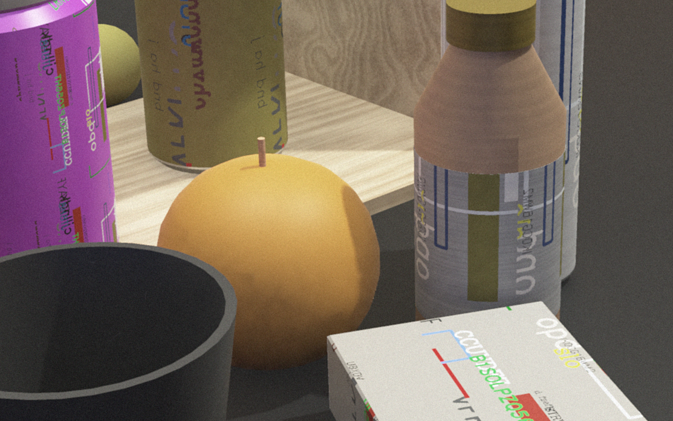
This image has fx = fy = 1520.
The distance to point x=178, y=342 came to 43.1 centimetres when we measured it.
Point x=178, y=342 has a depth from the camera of 43.1 centimetres.
